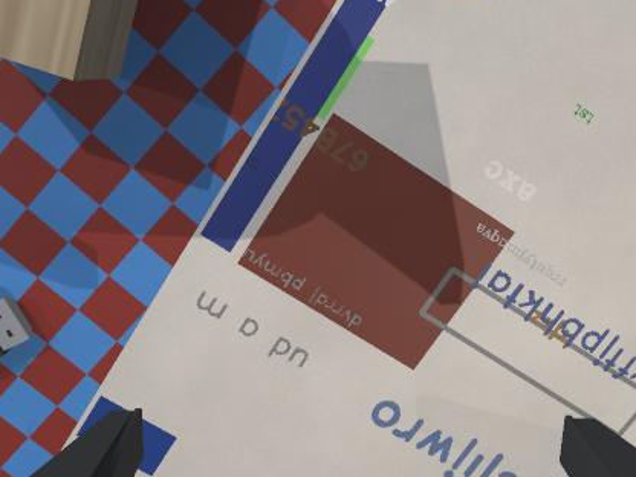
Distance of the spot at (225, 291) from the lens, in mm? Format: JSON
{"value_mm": 199}
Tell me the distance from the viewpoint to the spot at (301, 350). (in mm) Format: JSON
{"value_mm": 203}
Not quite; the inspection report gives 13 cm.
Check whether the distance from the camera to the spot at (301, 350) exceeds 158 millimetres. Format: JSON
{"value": false}
